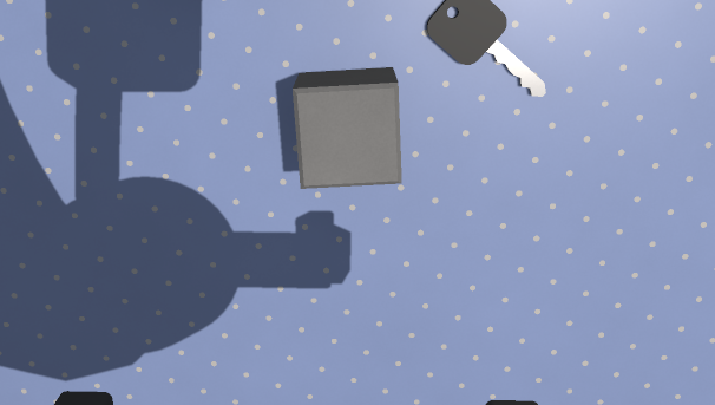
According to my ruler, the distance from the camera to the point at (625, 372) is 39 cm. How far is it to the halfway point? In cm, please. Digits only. 19.5
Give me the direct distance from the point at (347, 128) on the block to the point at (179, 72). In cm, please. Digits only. 9.2
